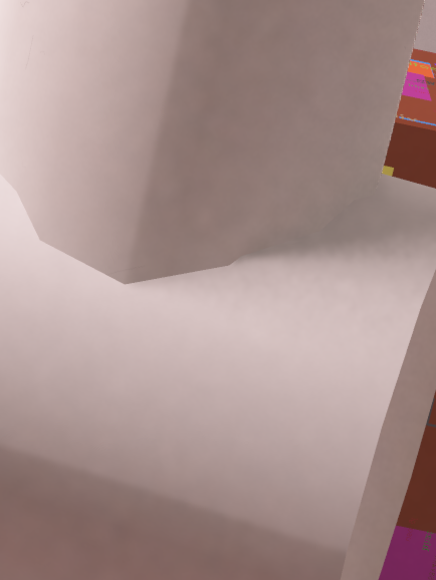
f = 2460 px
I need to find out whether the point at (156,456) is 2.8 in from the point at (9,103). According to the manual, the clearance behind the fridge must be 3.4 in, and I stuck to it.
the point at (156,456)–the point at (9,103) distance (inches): 2.3
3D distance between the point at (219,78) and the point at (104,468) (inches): 2.4
